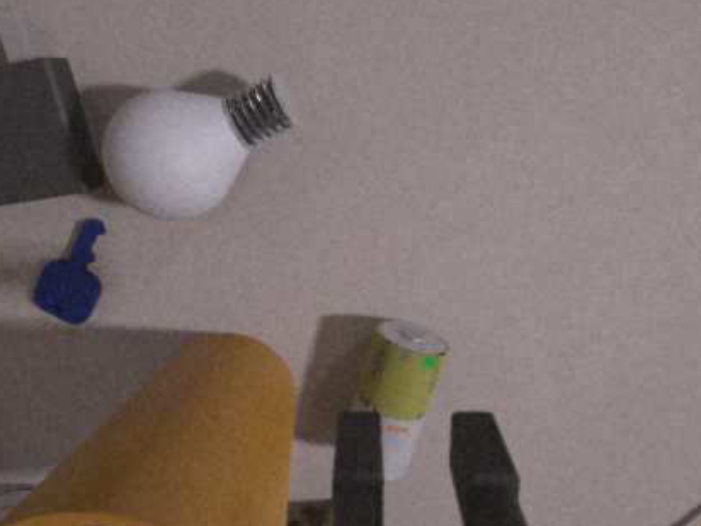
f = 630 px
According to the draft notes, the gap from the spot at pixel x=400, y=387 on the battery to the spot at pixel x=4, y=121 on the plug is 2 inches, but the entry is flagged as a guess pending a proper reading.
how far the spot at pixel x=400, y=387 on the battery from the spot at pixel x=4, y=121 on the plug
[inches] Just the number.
5.8
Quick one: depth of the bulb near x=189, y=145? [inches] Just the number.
7
